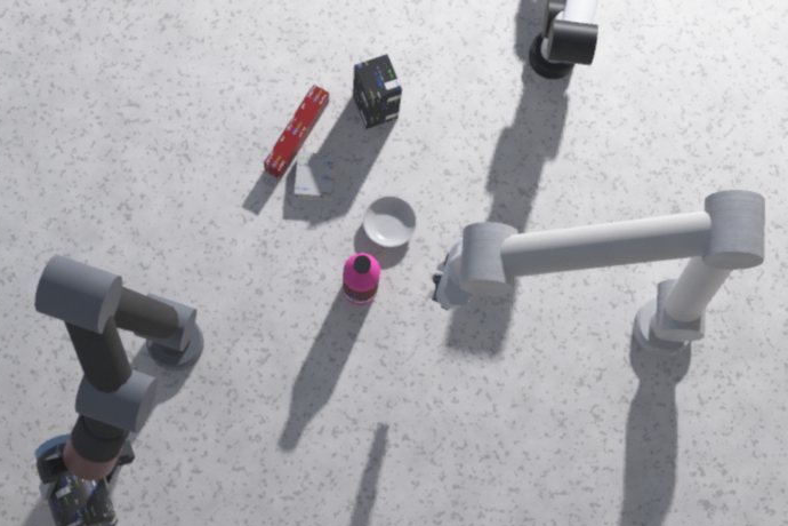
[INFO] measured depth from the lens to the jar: 1.8m
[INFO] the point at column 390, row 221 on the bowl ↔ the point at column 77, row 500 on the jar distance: 0.8m
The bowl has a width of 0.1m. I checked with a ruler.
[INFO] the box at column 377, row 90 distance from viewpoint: 2.3m
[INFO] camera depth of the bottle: 2.2m
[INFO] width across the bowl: 0.1m
